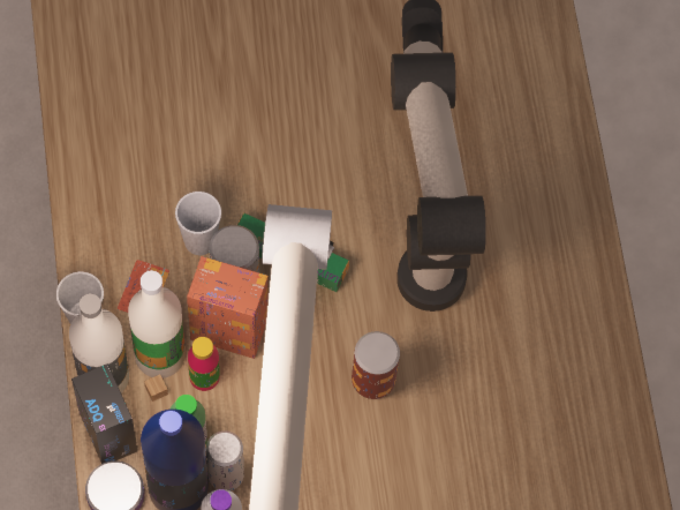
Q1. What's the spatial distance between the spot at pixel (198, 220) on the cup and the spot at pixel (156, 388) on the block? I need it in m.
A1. Taking depth into account, the spot at pixel (198, 220) on the cup and the spot at pixel (156, 388) on the block are 0.28m apart.

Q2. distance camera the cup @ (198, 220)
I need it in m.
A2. The distance between the lens and the cup @ (198, 220) is 3.52m.

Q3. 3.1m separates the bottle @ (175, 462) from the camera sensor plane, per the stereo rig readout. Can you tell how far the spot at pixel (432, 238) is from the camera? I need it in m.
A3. Along the camera's viewing axis, the spot at pixel (432, 238) is 3.1m out.

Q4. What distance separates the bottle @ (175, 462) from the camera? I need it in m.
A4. The depth of the bottle @ (175, 462) is 3.1m.

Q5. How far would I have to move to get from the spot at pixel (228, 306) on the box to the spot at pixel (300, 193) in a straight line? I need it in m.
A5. The segment joining the spot at pixel (228, 306) on the box and the spot at pixel (300, 193) has a length of 0.33m.

